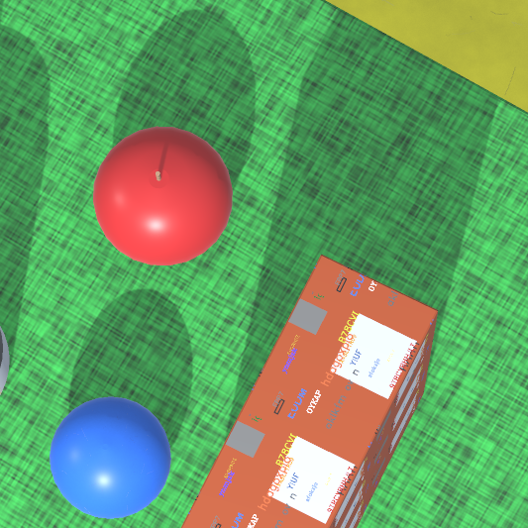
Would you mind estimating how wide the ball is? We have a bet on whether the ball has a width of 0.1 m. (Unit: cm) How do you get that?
Distance ≈ 144.0 cm
Edges: (54, 476), (167, 438)
Span in pixels = √((167 - 54)² + (476 - 438)²) = 119 px
Focal length ≈ 2650 px
True span = distance · span in pixels / focal length = 144.0 · 119 / 2650 = 6.5 cm
